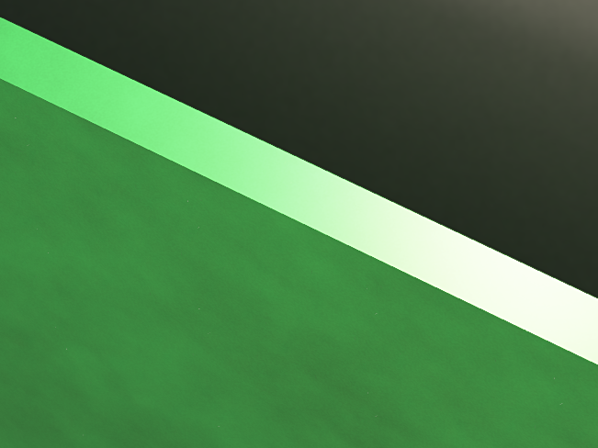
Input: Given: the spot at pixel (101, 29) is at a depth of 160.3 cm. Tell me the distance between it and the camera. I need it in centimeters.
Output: You said it's 160.3 cm.
